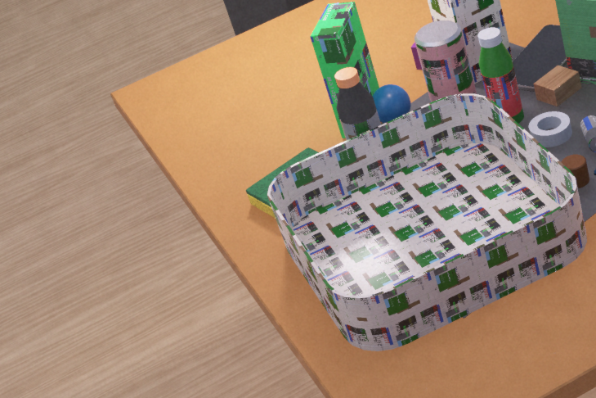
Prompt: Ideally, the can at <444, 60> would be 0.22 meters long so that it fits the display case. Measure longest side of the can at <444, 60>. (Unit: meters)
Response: About 0.1 meters

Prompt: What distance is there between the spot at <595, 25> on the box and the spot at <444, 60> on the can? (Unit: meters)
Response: About 0.21 meters

